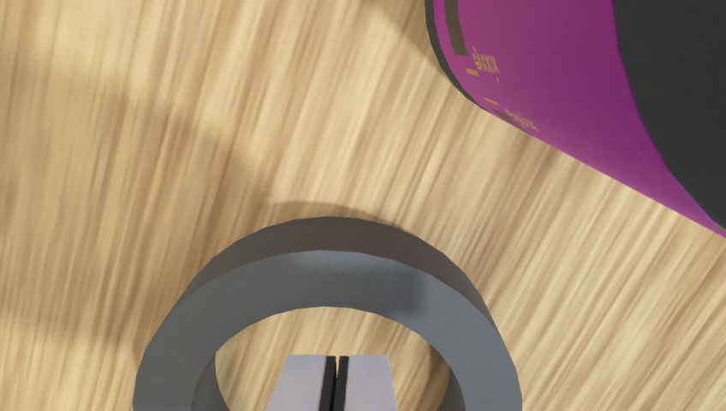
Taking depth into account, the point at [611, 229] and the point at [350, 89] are 8.6 cm apart.
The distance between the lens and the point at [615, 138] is 4.4 cm.
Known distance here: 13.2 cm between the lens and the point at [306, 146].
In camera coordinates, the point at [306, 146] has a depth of 13.2 cm.
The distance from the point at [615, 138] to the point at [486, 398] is 10.5 cm.
